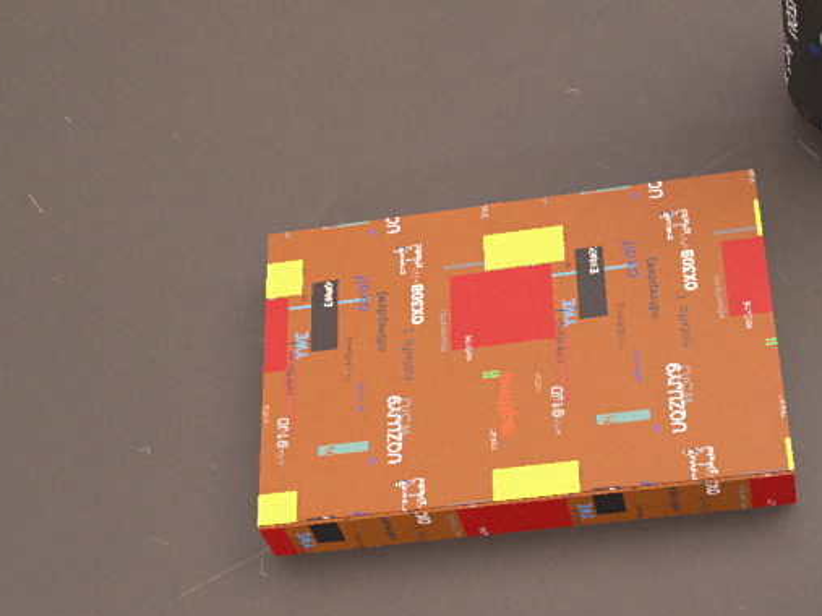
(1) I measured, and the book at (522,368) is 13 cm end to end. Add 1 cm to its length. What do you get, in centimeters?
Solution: 14 cm.
